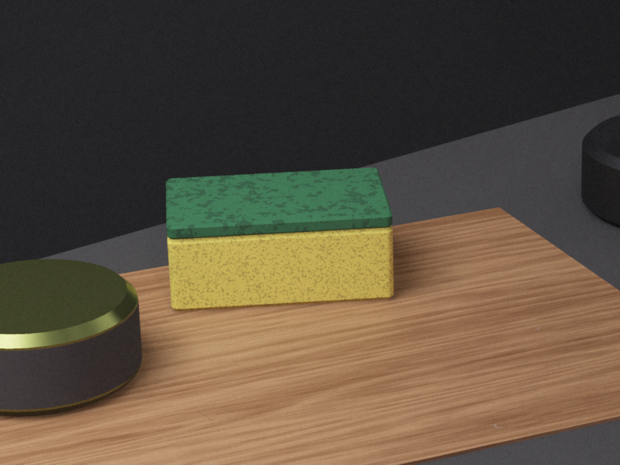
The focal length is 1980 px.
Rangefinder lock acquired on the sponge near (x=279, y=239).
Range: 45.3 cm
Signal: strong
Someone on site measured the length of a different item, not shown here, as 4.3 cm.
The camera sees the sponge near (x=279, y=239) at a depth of 45.3 cm.
